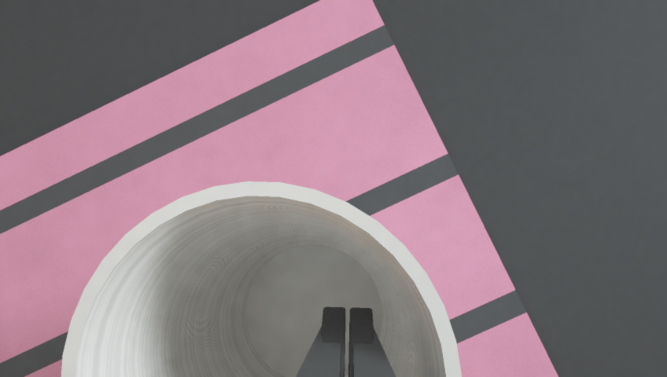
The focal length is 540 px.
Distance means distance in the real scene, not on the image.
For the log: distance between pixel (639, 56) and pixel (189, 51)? 17.6cm
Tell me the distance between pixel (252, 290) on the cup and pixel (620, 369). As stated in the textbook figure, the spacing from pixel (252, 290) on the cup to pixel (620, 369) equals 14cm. 14cm
